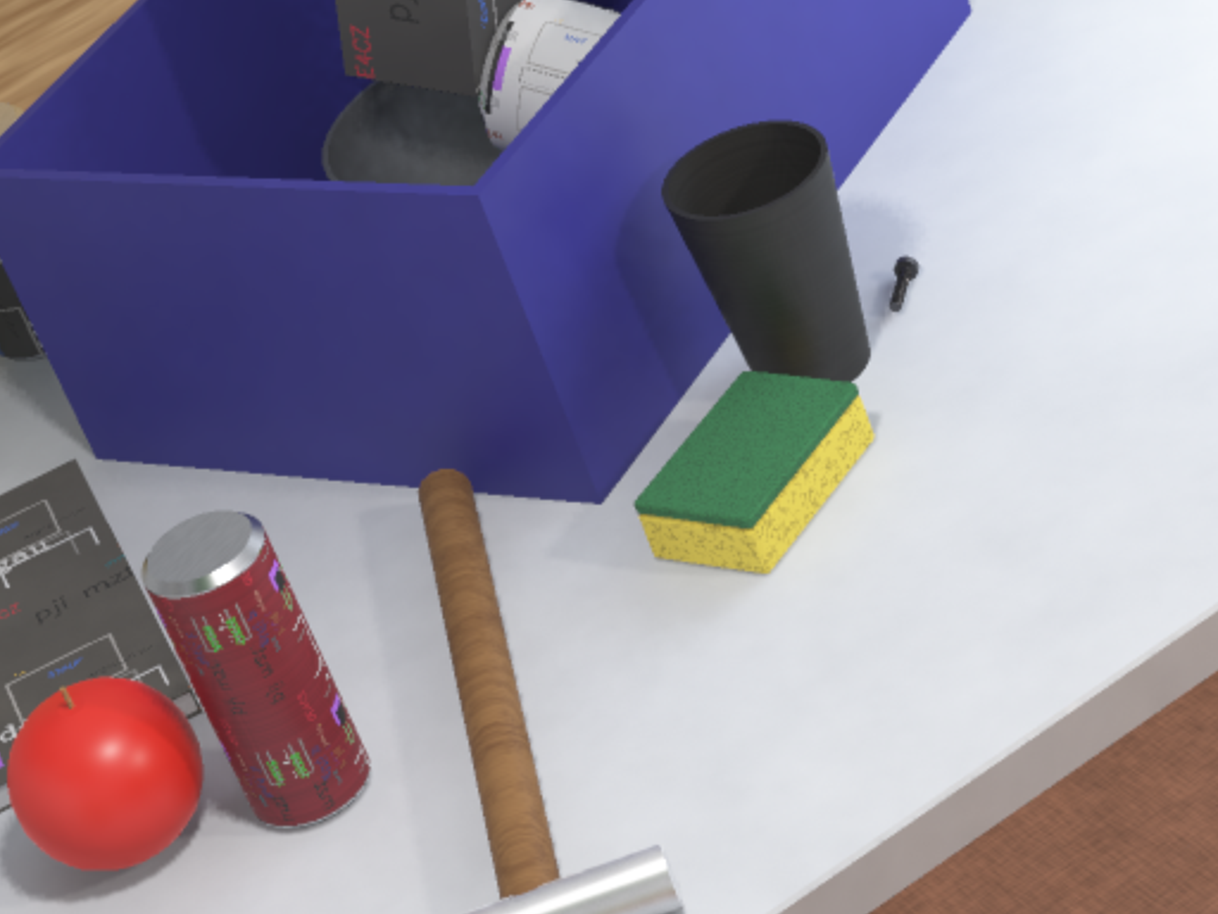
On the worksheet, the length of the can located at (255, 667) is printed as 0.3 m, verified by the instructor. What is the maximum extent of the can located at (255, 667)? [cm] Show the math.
True span = 30.0 cm (given)
Answer: 30.0 cm
